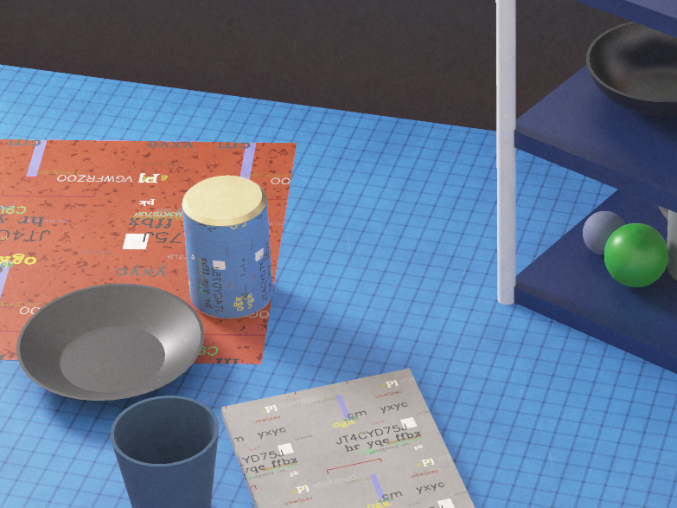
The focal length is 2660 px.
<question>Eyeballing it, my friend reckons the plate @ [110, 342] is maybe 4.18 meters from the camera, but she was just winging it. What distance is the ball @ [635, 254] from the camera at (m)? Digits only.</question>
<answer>2.32</answer>
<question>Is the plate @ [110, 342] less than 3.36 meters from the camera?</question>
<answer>Yes</answer>
